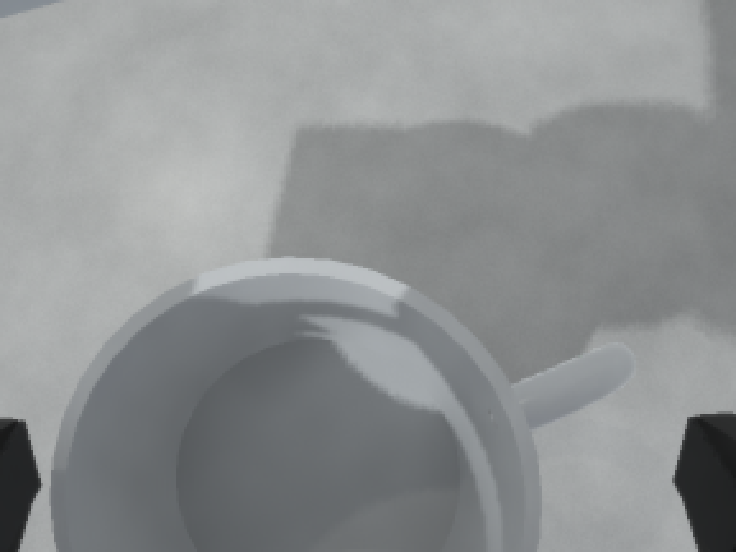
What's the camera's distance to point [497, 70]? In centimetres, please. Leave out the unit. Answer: 24.6
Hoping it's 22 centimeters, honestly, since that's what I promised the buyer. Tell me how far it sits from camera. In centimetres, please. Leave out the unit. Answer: 24.6
